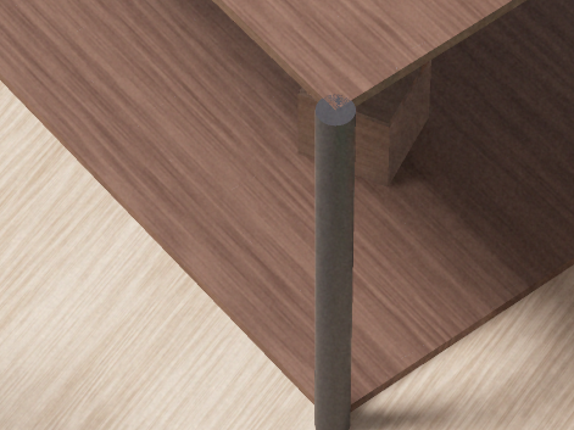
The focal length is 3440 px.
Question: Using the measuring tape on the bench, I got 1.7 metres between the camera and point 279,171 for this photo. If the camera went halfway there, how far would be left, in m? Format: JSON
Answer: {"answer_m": 0.85}

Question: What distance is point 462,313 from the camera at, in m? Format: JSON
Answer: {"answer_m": 1.65}

